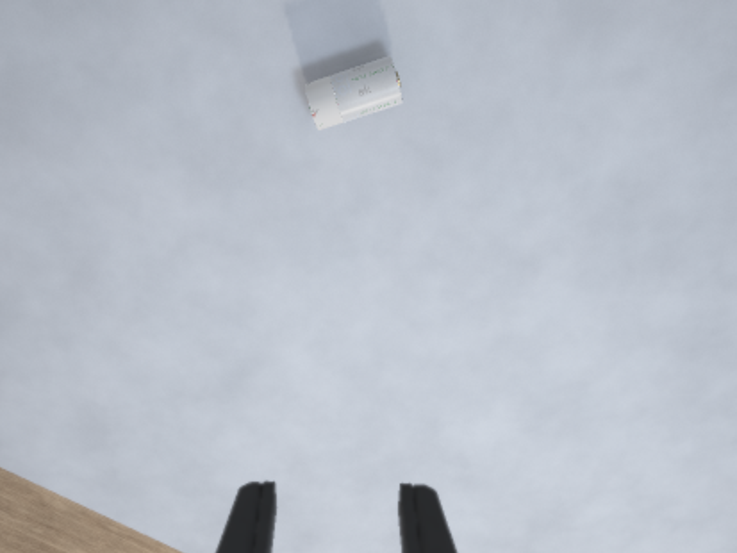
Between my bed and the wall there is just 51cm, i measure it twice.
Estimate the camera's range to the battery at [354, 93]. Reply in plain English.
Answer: Somewhere near 35.4cm.
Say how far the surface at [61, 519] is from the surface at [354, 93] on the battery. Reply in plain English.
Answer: Just about 151.4cm.
